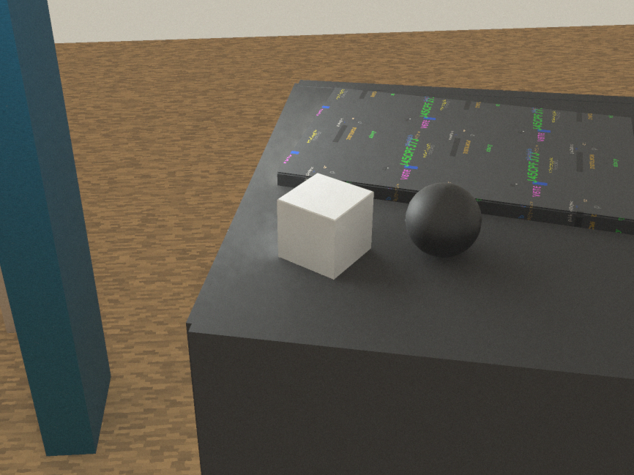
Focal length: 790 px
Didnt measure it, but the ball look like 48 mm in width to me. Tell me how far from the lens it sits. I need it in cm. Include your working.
Real span ≈ 4.1 cm
Edge pixels: (405, 219), (481, 219)
Span in the image = 481 - 405 = 76 px
Depth = focal length * real span / span in the image = 790 * 4.1 / 76 = 42.6 cm
